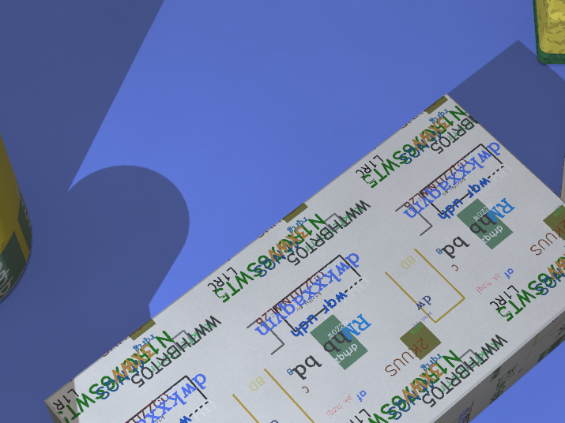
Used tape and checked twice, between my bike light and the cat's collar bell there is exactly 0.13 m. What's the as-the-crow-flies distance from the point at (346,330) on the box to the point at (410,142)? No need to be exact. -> Approximately 0.07 m
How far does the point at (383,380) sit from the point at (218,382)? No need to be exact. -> Approximately 0.05 m
